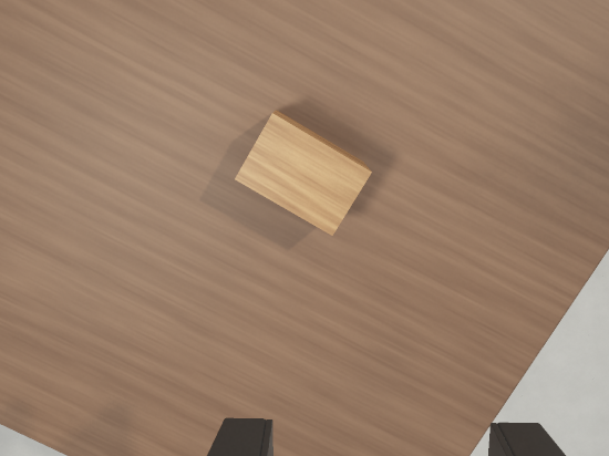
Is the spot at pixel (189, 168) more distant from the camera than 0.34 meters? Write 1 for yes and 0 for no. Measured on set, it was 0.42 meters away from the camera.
1
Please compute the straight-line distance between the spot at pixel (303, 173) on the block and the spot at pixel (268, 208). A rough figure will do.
0.07 meters
